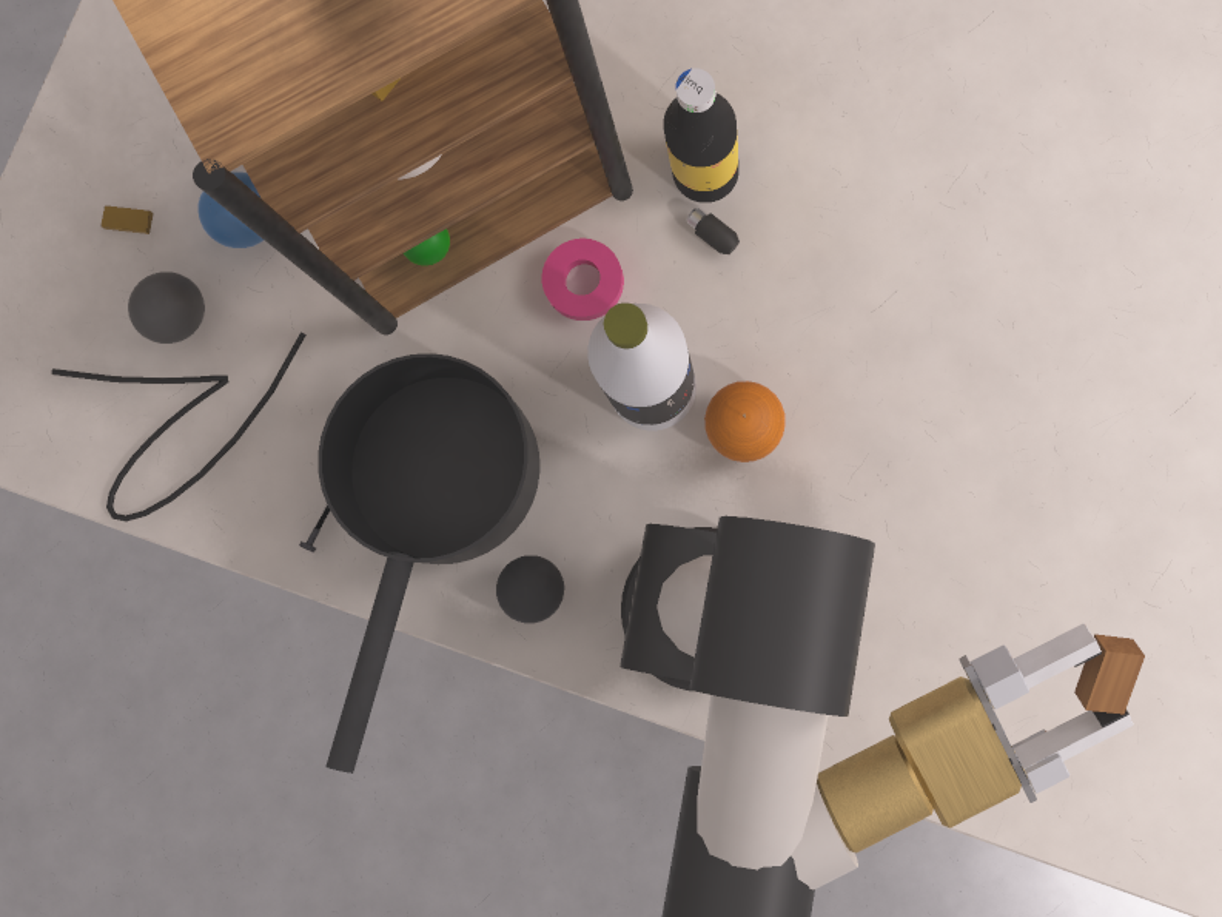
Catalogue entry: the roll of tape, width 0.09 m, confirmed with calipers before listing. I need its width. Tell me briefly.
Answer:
0.09 m
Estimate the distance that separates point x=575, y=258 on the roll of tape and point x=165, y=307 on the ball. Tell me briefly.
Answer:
I get 0.45 m.
